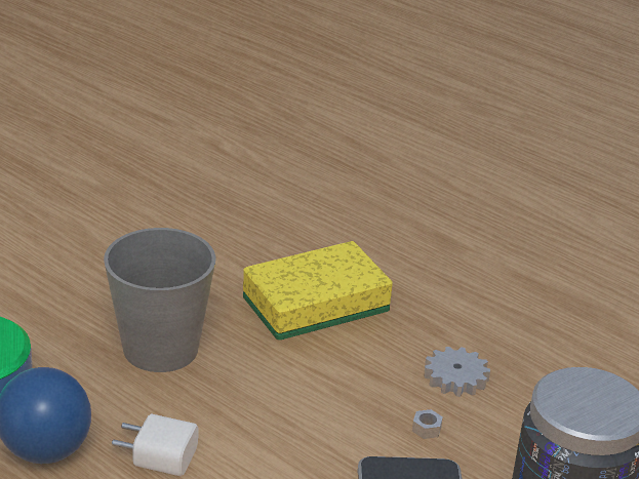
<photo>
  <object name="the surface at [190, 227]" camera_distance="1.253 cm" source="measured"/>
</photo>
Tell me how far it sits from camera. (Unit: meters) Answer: About 1.253 meters, going by the photo. Is 1.253 cm a typo?
